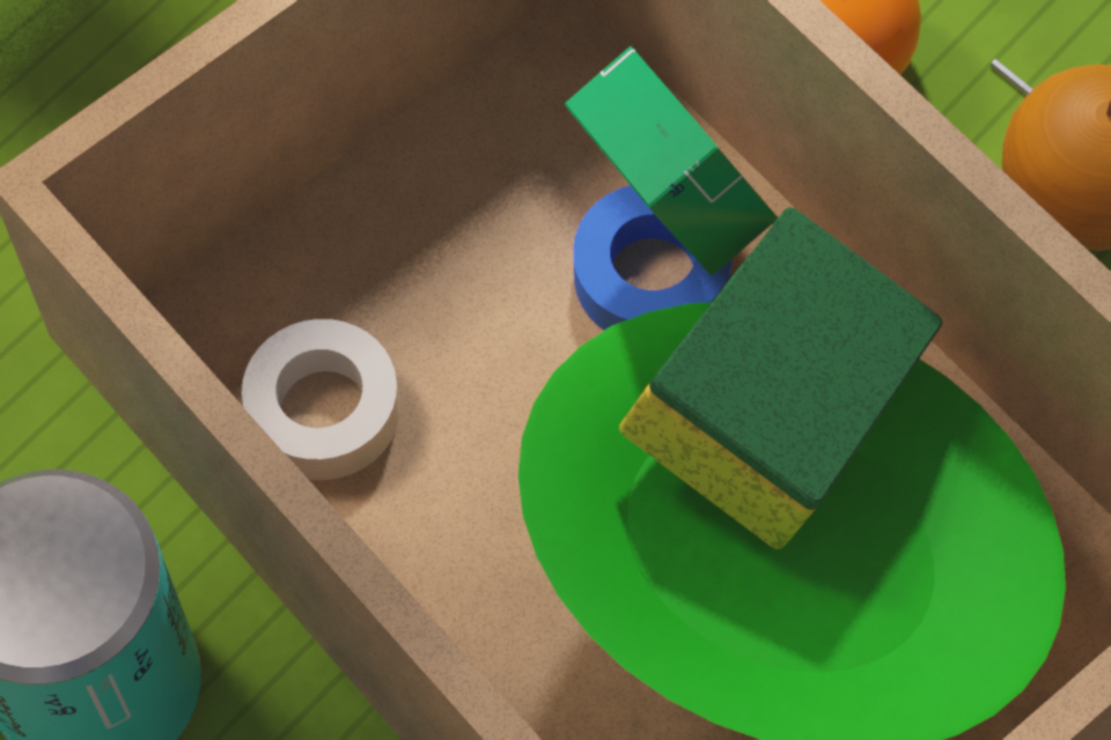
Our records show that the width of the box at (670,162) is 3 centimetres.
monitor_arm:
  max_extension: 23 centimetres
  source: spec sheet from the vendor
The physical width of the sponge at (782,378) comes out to 6.6 centimetres.
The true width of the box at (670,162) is 3 centimetres.
